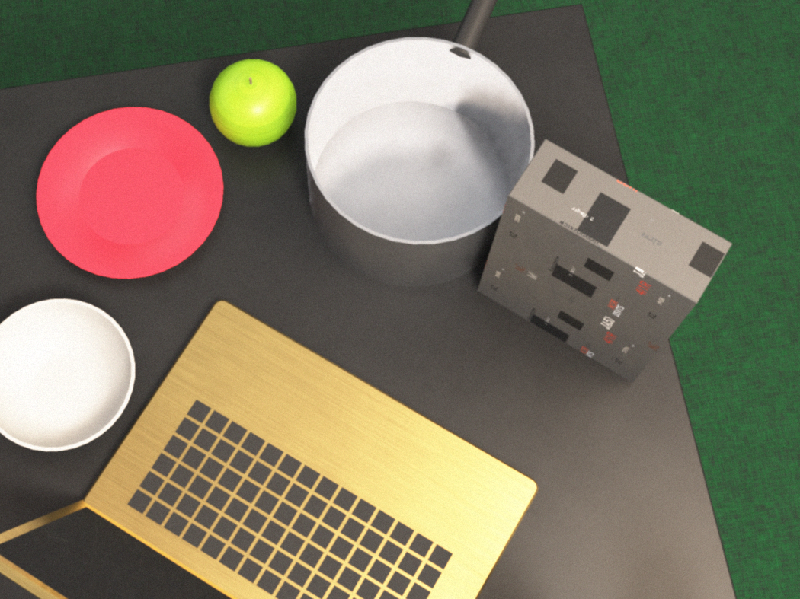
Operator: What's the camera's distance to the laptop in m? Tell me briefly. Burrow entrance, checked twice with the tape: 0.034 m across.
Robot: It's roughly 1.172 m from the lens.
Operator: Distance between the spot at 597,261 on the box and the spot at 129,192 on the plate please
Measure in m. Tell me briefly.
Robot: About 0.464 m.
